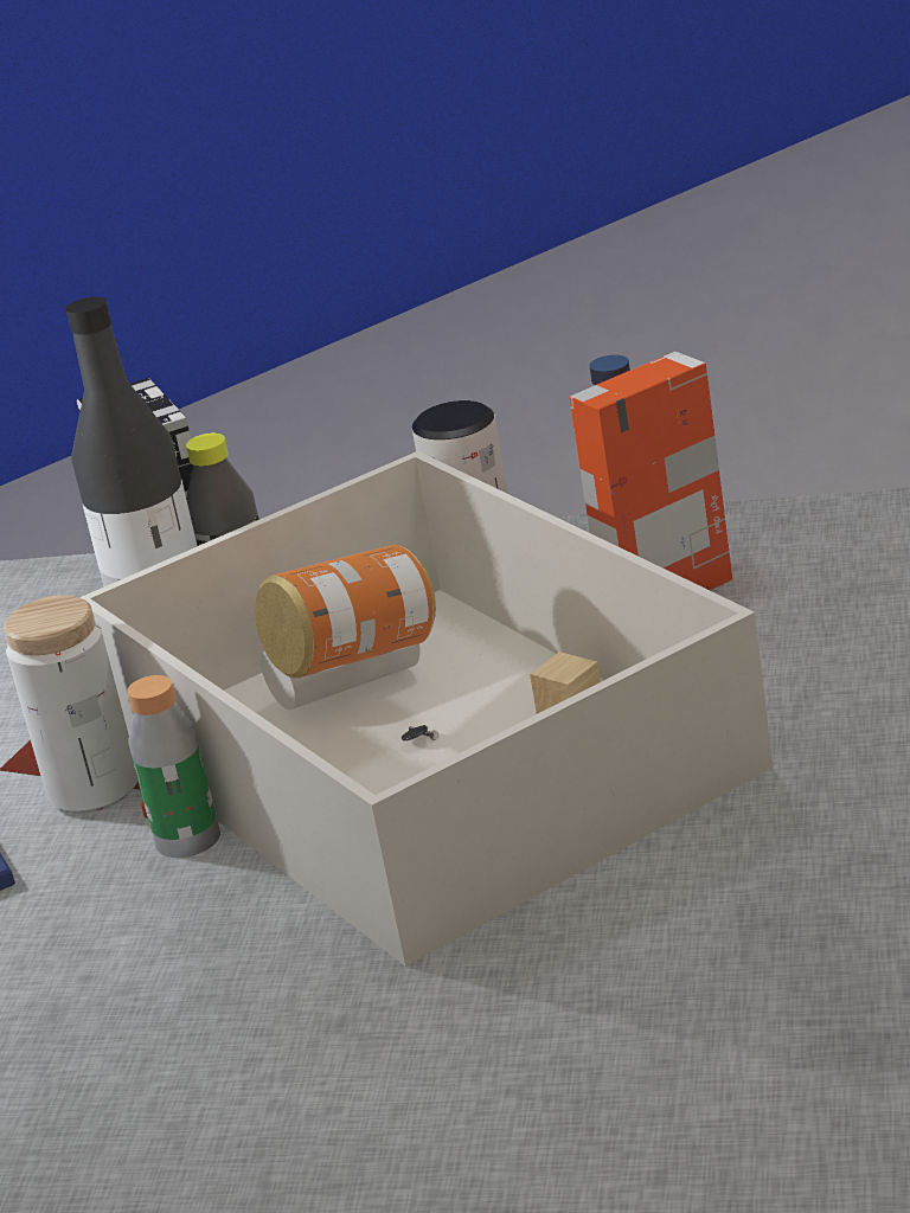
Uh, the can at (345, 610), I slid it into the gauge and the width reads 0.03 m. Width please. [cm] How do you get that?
True size ~ 3.0 cm, as given
So the width is 3.0 cm.
